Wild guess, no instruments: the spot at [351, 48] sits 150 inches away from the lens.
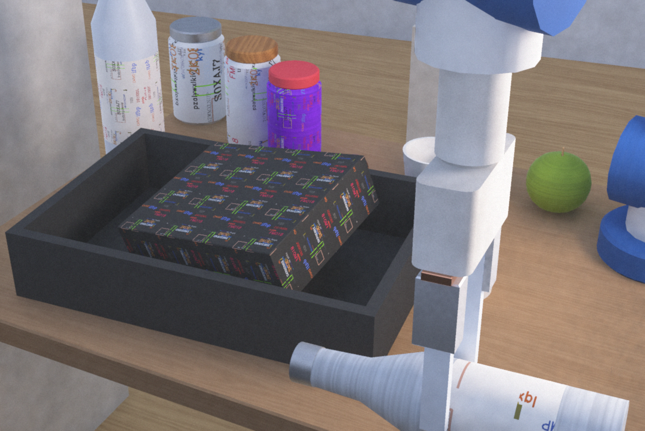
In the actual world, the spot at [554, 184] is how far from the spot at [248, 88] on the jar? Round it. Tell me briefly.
I'd say 16 inches.
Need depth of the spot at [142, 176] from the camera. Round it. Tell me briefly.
About 45 inches.
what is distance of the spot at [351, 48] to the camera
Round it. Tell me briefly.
Around 135 inches.
